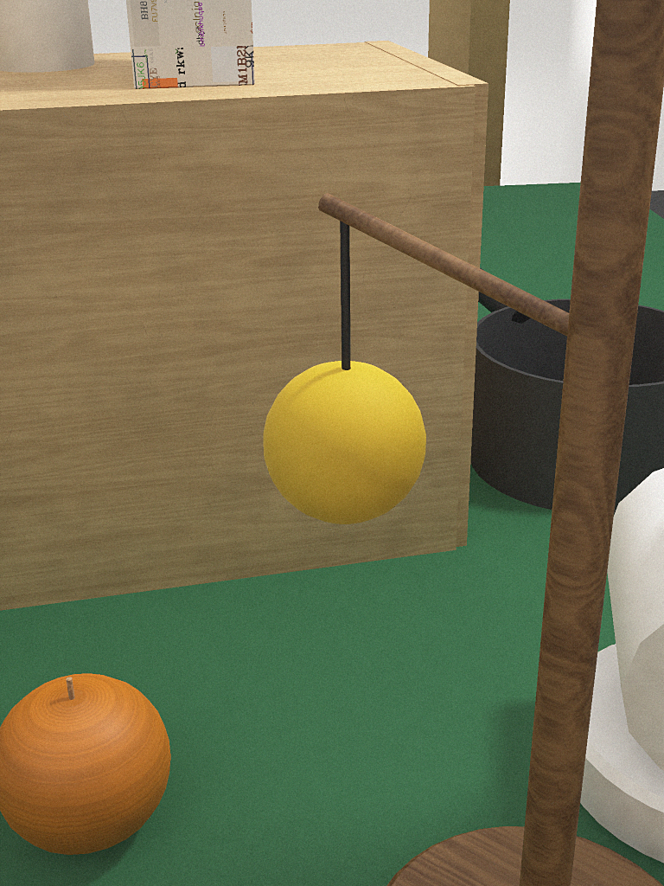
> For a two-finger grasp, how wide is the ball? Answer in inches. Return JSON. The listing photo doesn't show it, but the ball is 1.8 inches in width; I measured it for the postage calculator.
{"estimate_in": 1.8}
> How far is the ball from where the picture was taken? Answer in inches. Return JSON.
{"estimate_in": 11.5}
